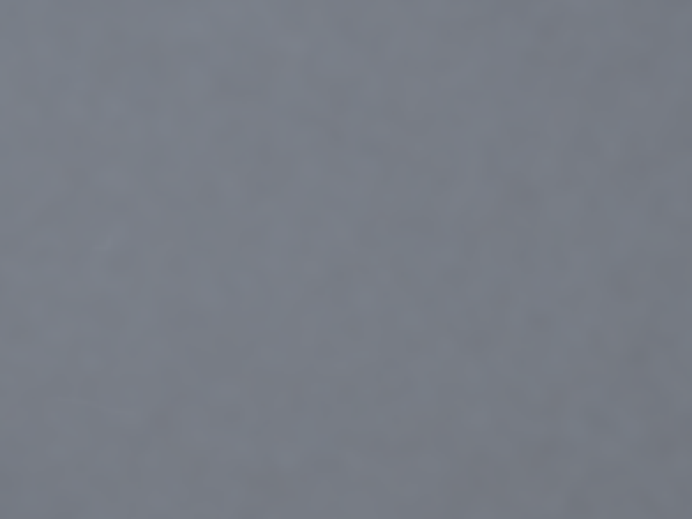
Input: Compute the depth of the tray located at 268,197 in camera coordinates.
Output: 14.5 cm.
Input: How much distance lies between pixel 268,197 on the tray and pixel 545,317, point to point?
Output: 3.6 cm.
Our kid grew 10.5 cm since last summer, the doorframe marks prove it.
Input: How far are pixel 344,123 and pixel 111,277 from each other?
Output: 3.3 cm.
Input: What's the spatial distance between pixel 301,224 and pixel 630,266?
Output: 3.9 cm.
